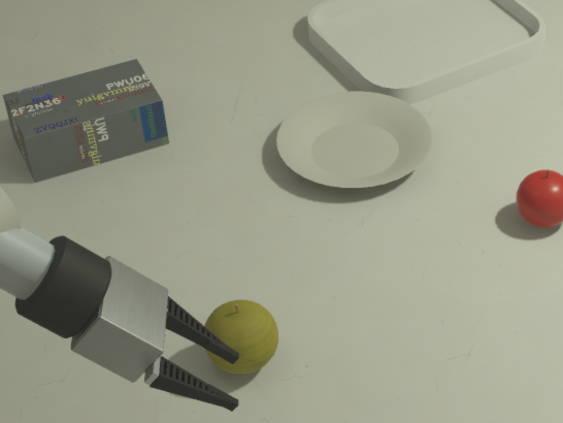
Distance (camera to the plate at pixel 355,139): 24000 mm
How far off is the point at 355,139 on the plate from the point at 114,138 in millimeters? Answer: 272 mm
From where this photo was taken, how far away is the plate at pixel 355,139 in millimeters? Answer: 24000 mm can't be right. It looks like about 1556 mm.
